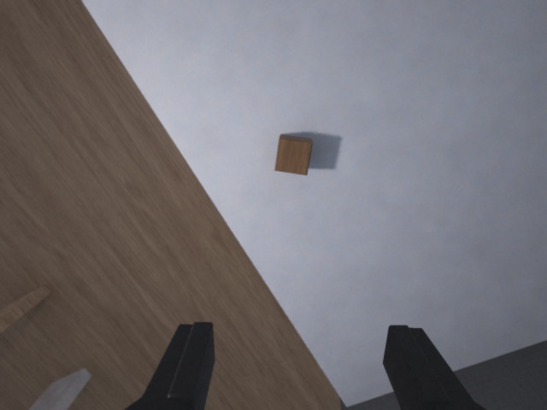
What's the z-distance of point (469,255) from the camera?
451 millimeters
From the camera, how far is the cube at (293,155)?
383 millimeters
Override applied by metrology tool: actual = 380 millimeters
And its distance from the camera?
380 millimeters
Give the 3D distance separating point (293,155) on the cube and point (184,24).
203 millimeters
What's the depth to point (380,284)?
473 millimeters
